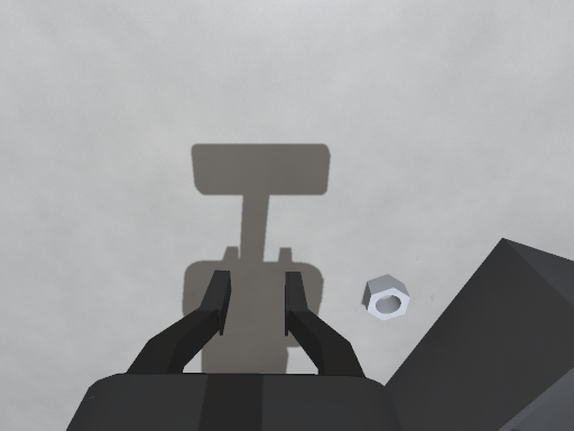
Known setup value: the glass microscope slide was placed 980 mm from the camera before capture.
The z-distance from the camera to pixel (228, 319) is 245 mm.
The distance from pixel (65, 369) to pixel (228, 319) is 152 mm.
